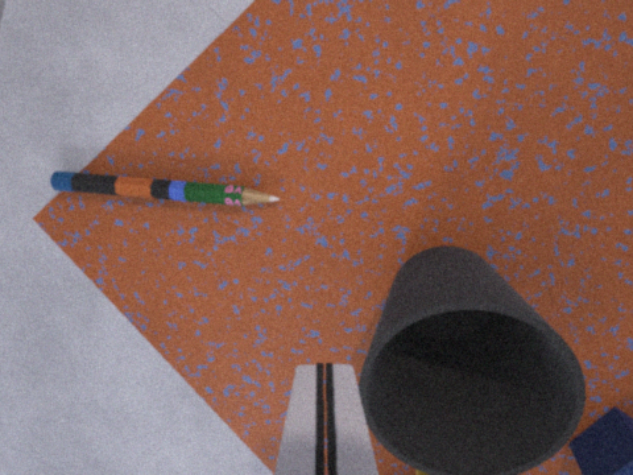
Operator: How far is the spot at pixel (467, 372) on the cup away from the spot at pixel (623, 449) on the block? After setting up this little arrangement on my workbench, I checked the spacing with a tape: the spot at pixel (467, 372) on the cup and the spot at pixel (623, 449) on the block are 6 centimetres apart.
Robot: I'll go with the given 6 centimetres.
